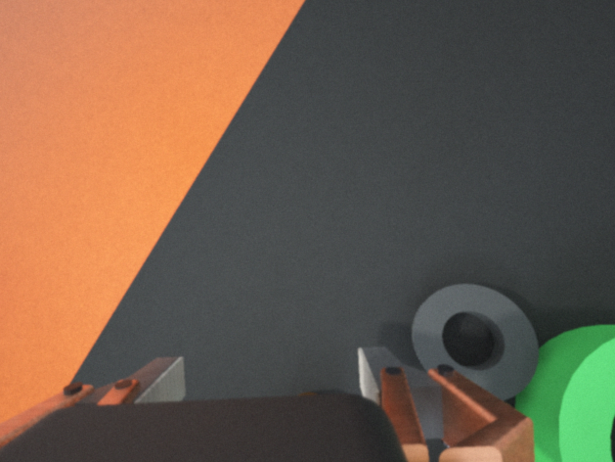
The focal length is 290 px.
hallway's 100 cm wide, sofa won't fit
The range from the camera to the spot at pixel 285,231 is 24 cm.
